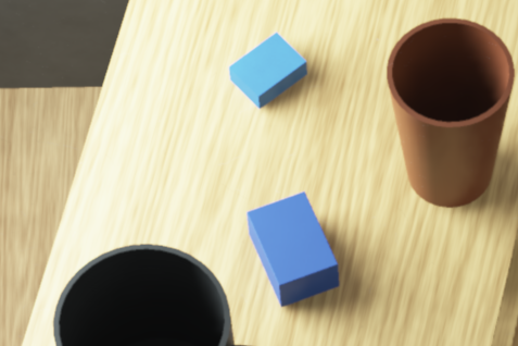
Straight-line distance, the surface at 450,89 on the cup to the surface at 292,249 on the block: 0.4 ft.
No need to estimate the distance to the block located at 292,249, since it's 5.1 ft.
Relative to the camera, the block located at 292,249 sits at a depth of 5.1 ft.
